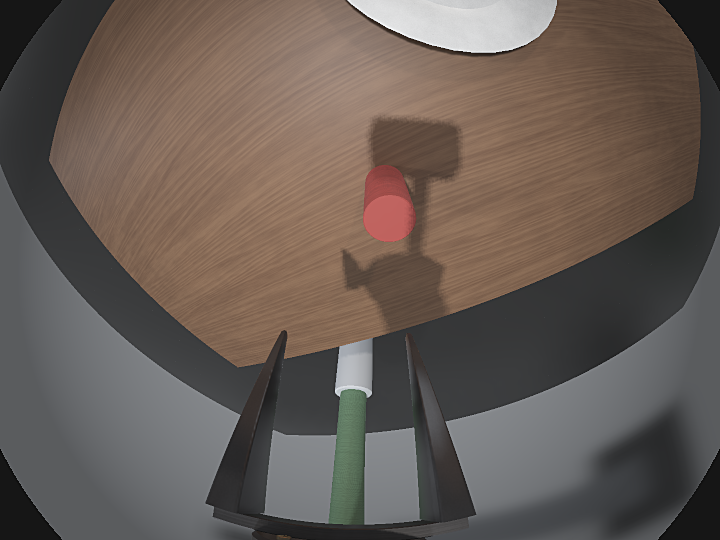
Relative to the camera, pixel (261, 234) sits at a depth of 12 inches.
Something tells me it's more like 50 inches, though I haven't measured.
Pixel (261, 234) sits 12 inches from the camera.
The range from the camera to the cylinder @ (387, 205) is 7 inches.
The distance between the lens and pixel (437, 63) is 7 inches.
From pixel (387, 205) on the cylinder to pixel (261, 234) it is 7 inches.
